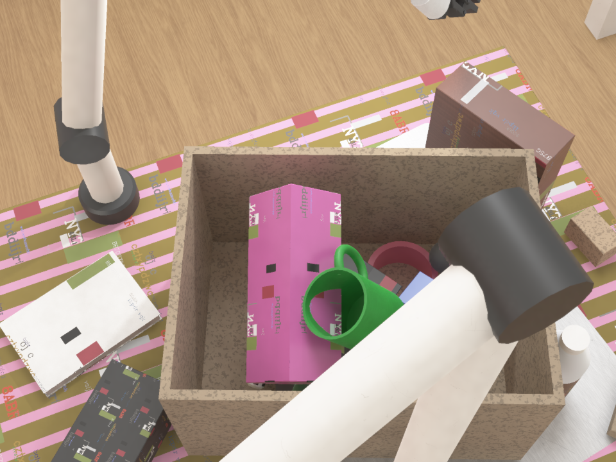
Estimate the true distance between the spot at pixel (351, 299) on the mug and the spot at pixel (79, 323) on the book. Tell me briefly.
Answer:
About 14.9 inches.
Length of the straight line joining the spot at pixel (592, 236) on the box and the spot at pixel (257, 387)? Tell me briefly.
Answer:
They're about 18.9 inches apart.
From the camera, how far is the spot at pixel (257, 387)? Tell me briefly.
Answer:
Approximately 41.2 inches.
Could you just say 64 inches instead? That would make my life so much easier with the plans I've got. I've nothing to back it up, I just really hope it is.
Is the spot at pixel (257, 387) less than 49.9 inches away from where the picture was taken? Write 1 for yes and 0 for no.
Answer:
1
